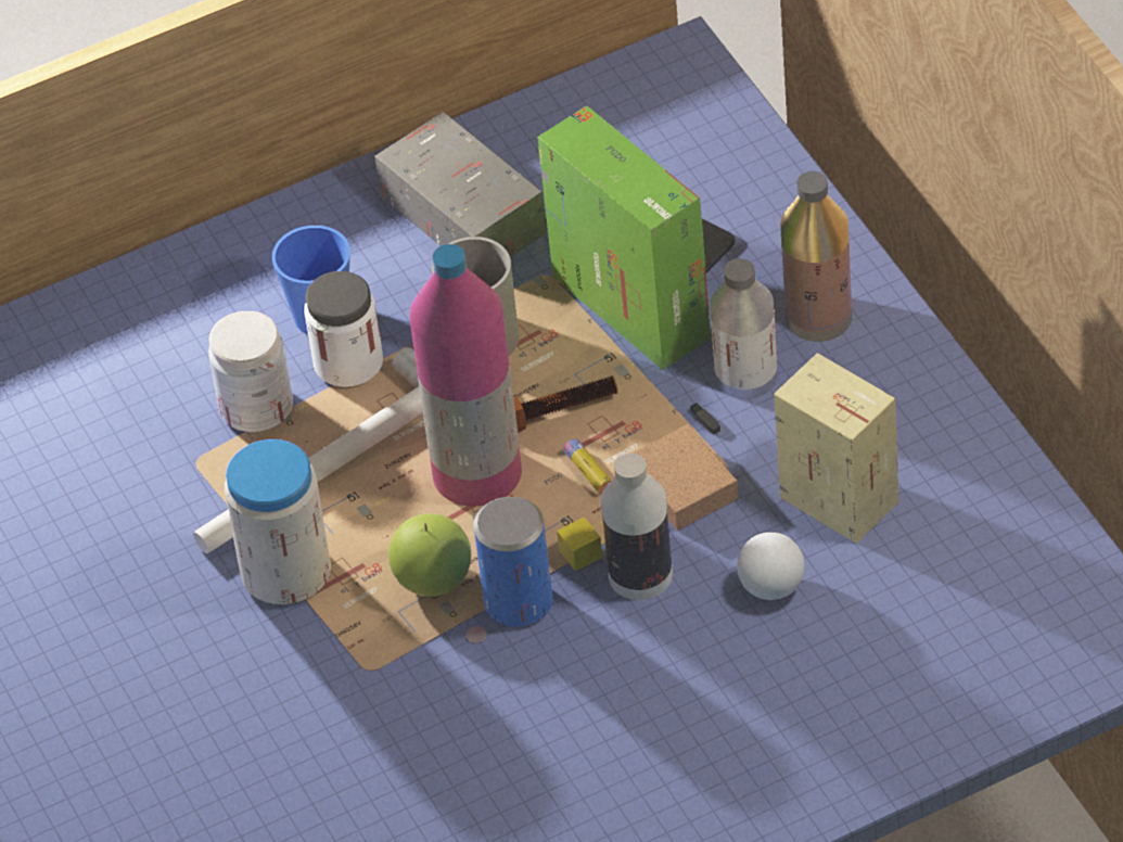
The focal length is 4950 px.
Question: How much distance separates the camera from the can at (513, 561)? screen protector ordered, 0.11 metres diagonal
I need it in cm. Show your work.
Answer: Actual size ≈ 6.5 cm
Edge pixels: (478, 566), (547, 557)
Size in pixels = sqrt((547 - 478)^2 + (566 - 557)^2) = 70 px
Depth = focal length * actual size / size in pixels = 4950 * 6.5 / 70 = 459.6 cm
